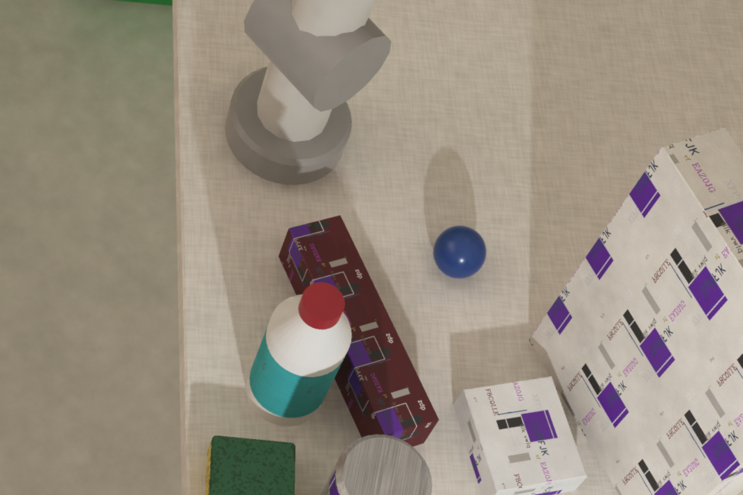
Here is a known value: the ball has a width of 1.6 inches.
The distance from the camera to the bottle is 41.6 inches.
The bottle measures 2.2 inches across.
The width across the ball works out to 1.6 inches.
